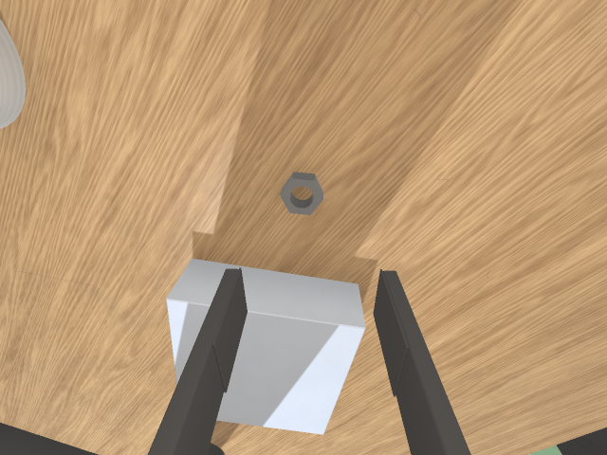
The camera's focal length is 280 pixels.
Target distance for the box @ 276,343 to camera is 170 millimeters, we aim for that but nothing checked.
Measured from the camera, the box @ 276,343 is 217 millimeters away.
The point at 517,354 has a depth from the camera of 281 millimeters.
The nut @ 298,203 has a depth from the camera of 202 millimeters.
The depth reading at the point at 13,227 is 233 millimeters.
